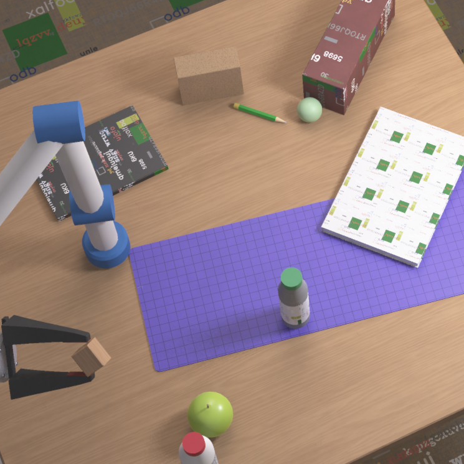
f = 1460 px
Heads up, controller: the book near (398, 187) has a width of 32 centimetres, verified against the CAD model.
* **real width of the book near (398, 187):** 32 centimetres.
